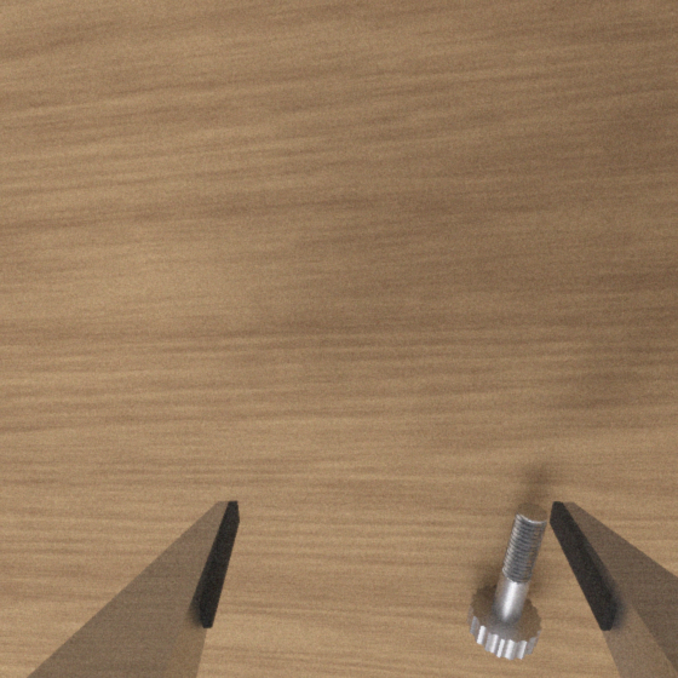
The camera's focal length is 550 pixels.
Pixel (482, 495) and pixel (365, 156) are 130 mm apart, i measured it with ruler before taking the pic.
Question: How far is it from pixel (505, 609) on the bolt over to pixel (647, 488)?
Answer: 68 mm

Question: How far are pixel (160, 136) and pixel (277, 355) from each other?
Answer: 82 mm

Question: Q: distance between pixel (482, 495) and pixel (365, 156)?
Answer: 130 mm

